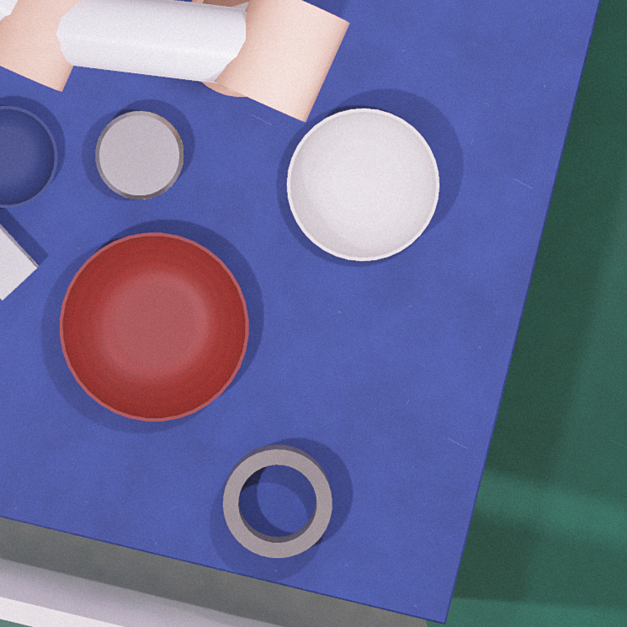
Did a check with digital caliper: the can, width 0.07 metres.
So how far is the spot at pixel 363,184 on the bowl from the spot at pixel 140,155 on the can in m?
approx. 0.18 metres

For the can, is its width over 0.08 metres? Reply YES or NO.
NO

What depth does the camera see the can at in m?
approx. 2.99 metres

